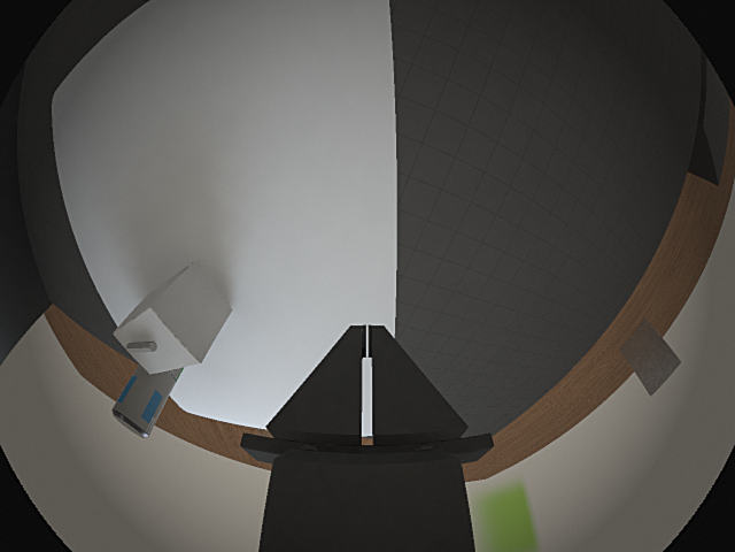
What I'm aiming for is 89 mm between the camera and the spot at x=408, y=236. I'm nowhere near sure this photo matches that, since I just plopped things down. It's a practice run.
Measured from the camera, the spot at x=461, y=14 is 96 mm away.
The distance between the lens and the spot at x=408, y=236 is 186 mm.
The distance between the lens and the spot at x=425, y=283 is 208 mm.
